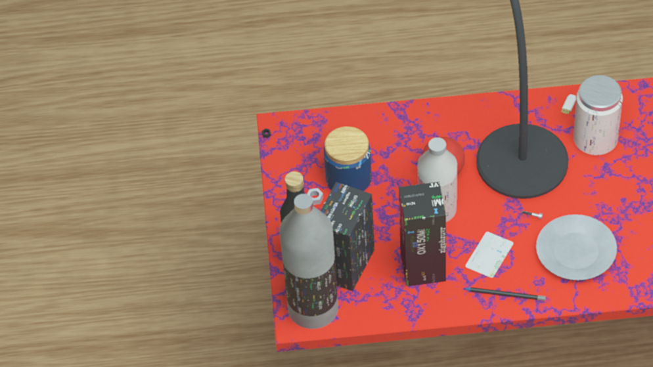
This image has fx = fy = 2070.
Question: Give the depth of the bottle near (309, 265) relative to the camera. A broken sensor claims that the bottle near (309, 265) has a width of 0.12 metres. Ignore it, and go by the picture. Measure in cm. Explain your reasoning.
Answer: Actual span ≈ 8.5 cm
Edges: (283, 264), (334, 258)
Span in pixels = √((334 - 283)² + (264 - 258)²) = 51 px
Depth = focal length × actual span / span in pixels = 2070 × 8.5 / 51 = 345.0 cm
